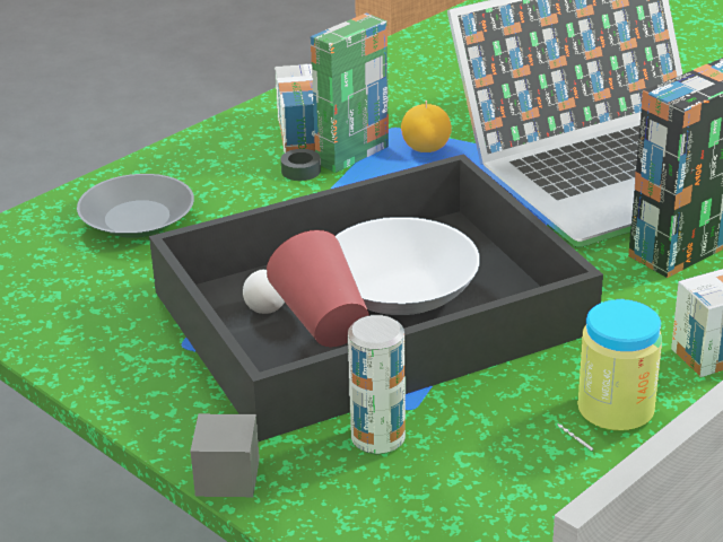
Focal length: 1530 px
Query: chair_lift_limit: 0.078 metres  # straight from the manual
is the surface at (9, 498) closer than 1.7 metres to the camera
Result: no
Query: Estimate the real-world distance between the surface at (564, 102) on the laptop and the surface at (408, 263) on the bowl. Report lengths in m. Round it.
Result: 0.4 metres
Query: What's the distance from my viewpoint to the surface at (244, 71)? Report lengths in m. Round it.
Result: 3.7 metres
